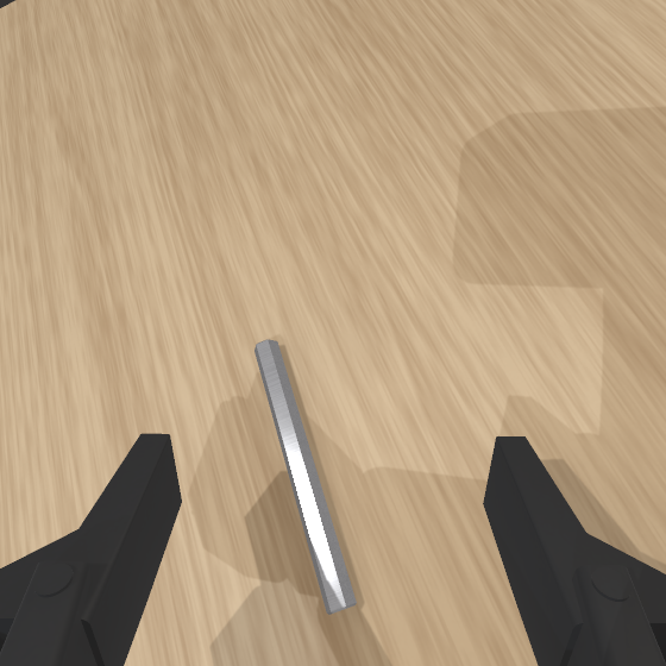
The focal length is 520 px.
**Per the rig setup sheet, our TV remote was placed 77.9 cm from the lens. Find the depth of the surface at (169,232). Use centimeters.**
The distance from the camera to the surface at (169,232) is 16.6 cm.

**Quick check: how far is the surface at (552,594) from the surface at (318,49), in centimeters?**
Going straight from the surface at (552,594) to the surface at (318,49) covers 18 cm.

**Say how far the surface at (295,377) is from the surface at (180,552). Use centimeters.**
The vector from the surface at (295,377) to the surface at (180,552) has a length of 5 cm.

